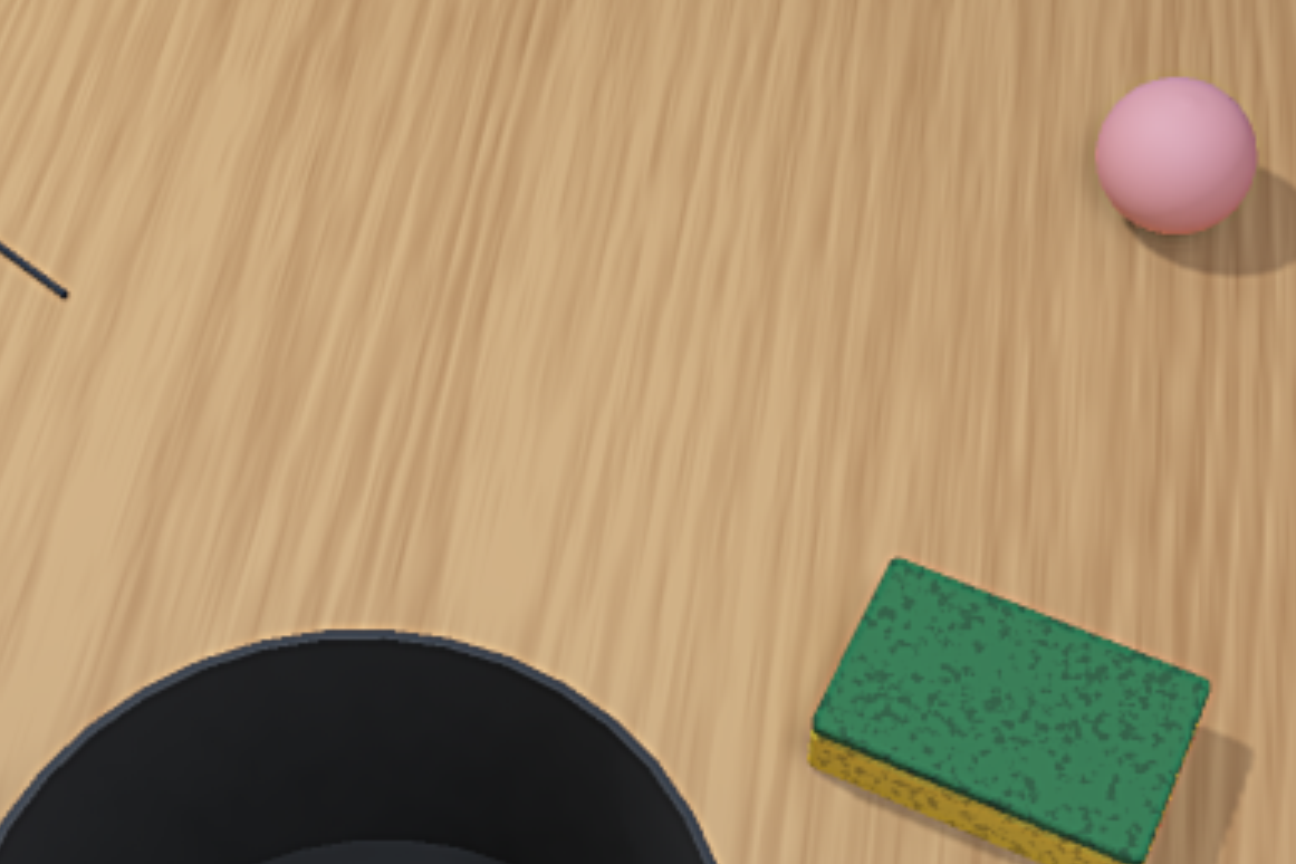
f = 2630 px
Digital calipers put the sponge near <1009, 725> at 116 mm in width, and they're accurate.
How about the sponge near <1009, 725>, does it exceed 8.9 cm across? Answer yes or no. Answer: Yes.
